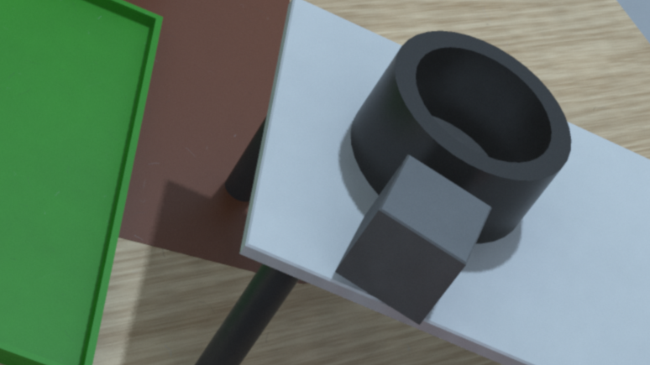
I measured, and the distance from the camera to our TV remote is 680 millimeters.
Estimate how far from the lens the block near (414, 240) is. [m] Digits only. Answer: 0.897
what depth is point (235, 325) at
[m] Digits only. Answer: 0.961
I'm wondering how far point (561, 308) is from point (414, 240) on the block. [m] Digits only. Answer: 0.117
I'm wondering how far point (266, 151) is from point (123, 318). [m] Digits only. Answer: 0.126
